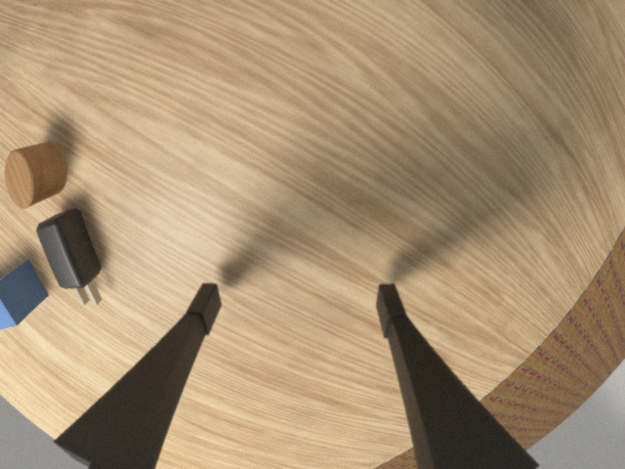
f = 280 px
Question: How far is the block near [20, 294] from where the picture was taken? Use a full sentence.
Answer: Relative to the camera, the block near [20, 294] sits at a depth of 12 centimeters.

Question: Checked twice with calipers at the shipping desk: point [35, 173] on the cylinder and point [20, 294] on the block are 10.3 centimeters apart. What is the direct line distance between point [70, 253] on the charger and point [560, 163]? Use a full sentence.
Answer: The Euclidean distance from point [70, 253] on the charger to point [560, 163] measures 26.8 centimeters.

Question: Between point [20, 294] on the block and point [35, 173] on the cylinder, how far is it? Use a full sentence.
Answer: In the real scene, point [35, 173] on the cylinder and point [20, 294] on the block are separated by 10.3 centimeters, point to point.

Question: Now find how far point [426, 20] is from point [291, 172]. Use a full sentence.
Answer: Measured point to point, point [291, 172] and point [426, 20] are 9.1 centimeters apart.

